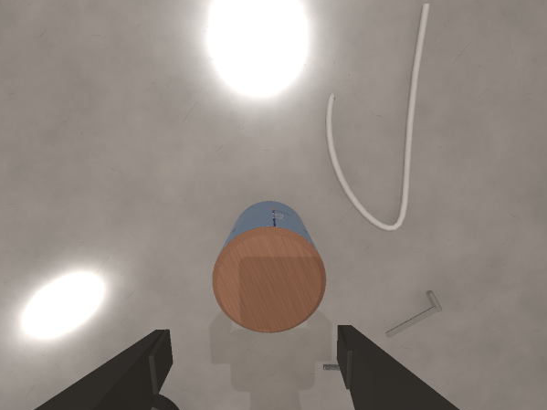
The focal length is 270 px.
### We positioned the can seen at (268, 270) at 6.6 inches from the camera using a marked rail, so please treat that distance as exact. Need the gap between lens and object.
6.6 inches

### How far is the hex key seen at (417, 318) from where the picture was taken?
11.5 inches

